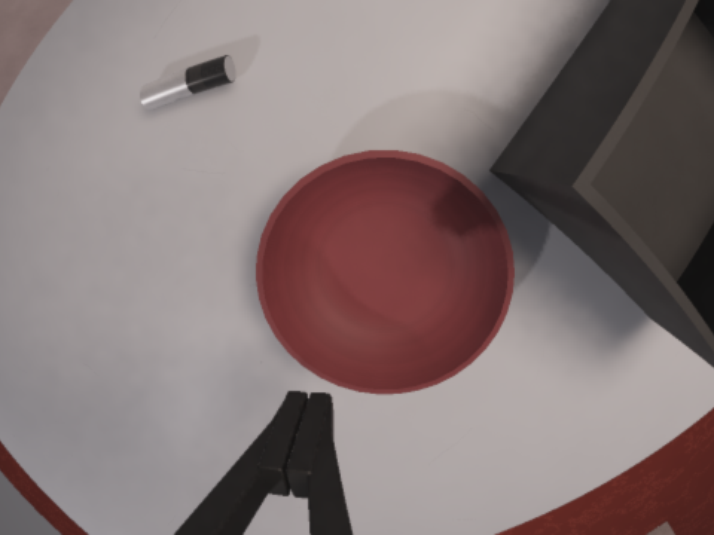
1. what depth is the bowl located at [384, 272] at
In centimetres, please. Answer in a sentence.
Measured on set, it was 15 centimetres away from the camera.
The depth is 15 centimeters.
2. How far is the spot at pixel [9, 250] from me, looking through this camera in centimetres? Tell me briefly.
Depth: 17.3 centimeters.
